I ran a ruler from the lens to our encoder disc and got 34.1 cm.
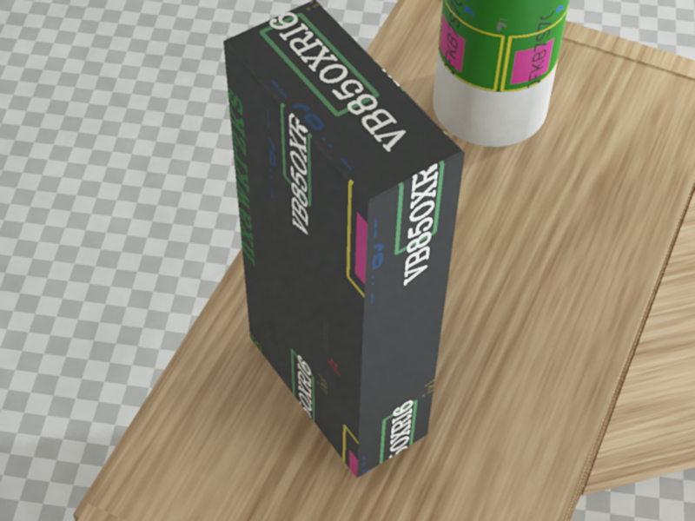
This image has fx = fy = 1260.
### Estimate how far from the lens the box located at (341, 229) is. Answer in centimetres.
41.4 centimetres

